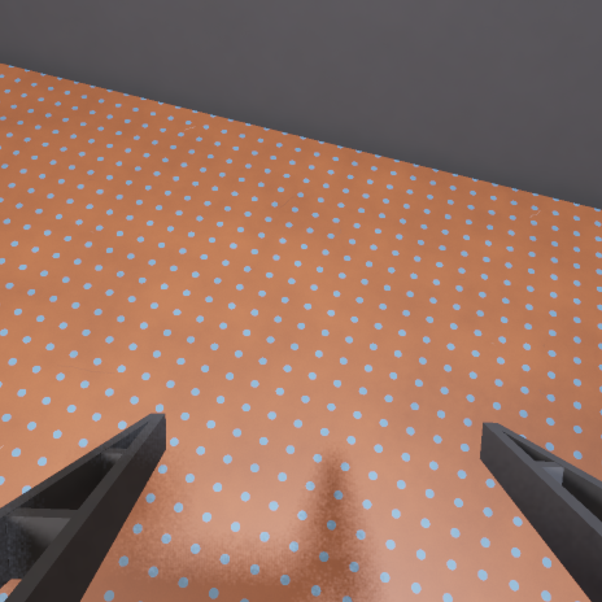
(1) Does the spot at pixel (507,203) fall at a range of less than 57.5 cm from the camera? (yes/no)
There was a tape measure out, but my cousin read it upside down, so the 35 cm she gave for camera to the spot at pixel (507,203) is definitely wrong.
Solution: yes
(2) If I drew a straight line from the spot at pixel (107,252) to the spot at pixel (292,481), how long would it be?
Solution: Just about 22.1 cm.
